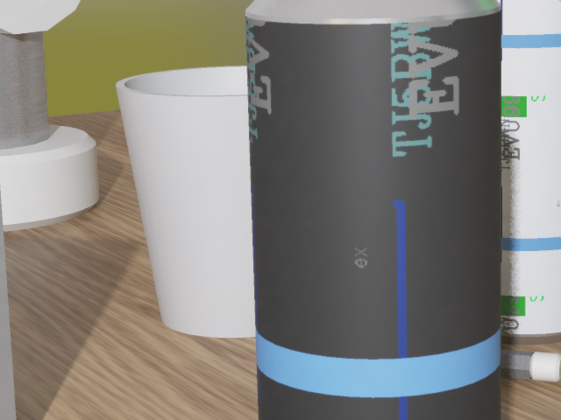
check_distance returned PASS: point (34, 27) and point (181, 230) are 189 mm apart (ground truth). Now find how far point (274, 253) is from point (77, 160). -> 371 mm
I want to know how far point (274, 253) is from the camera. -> 281 mm
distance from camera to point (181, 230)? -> 468 mm
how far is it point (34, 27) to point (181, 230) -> 189 mm
